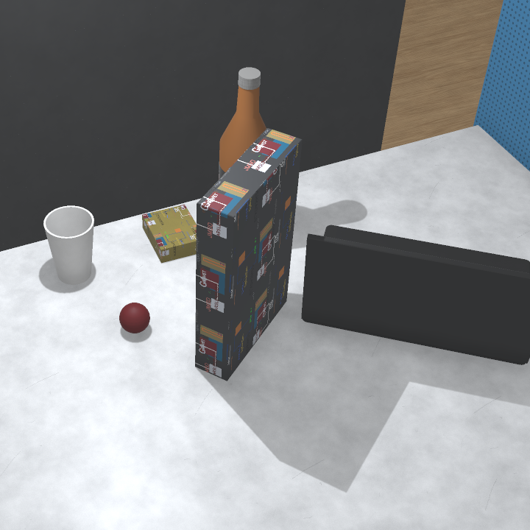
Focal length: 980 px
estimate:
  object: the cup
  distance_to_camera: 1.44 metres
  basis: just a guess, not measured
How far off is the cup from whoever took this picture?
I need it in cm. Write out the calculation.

Physical span: about 6.1 cm
Edge pixels: (49, 245), (92, 245)
Span in pixels = 92 - 49 = 43 px
Depth = focal length * physical span / span in pixels = 980 * 6.1 / 43 = 139.0 cm
